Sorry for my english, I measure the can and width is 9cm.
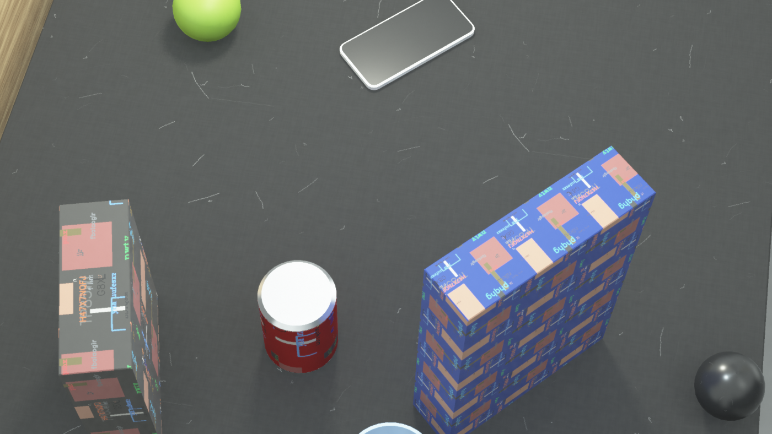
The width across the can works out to 9cm.
